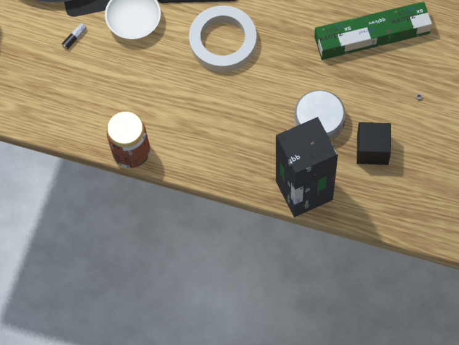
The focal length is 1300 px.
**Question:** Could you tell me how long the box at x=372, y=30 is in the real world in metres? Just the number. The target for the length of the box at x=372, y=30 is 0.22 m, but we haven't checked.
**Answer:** 0.2

